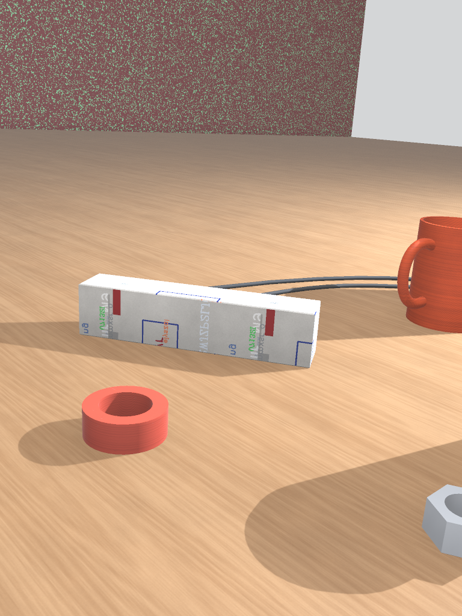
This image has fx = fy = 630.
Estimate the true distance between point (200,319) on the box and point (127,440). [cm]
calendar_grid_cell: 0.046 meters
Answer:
16.5
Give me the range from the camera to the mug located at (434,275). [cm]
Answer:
58.4
